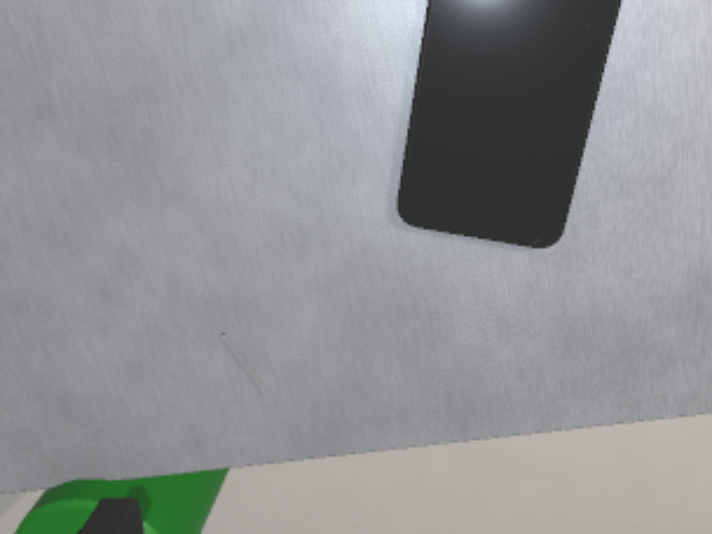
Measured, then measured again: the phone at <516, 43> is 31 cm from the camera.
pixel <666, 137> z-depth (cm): 32.3
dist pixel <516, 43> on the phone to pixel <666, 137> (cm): 7.7
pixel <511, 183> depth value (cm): 33.3
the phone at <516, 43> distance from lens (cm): 31
